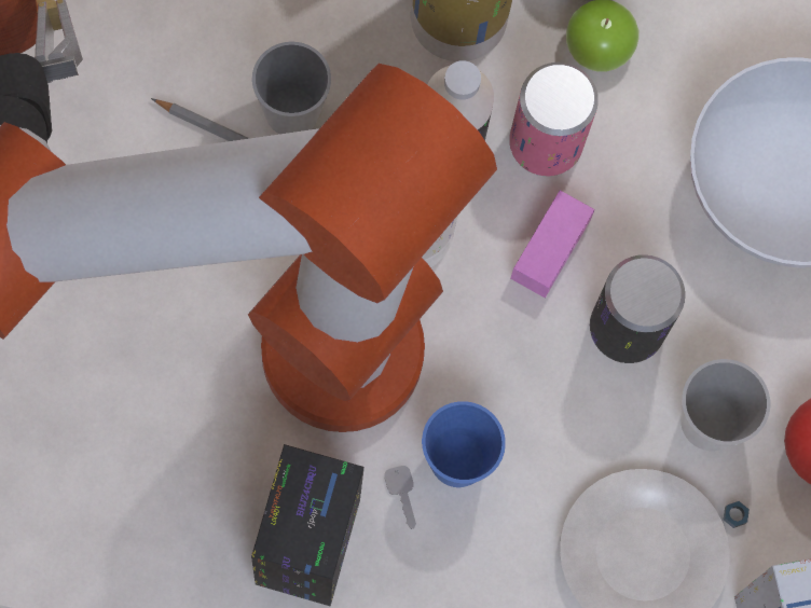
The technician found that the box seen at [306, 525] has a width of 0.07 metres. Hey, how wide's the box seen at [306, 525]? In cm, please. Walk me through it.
Real span = 7.0 cm (as stated)
Answer: 7.0 cm
